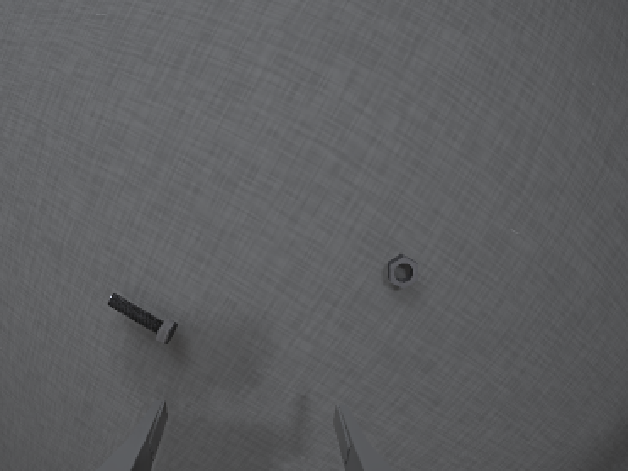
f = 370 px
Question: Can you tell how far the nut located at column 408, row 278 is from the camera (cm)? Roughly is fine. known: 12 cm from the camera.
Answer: 12 cm

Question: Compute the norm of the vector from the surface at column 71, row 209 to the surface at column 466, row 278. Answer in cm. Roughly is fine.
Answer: around 15 cm

